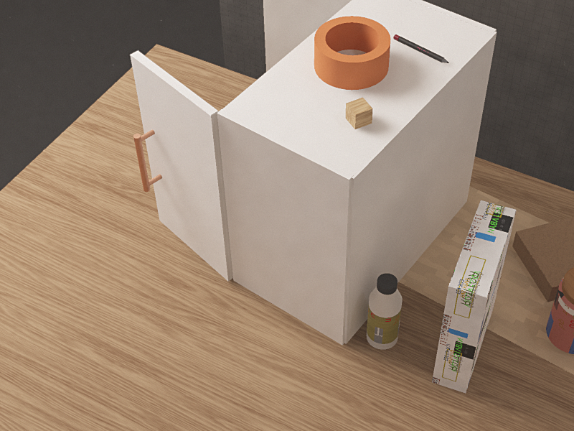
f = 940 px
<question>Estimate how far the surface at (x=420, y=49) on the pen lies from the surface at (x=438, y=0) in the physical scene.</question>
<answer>0.56 m</answer>
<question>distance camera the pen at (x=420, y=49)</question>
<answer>1.36 m</answer>
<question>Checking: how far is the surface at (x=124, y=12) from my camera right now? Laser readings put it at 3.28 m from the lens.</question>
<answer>3.28 m</answer>
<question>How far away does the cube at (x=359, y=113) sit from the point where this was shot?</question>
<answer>1.24 m</answer>
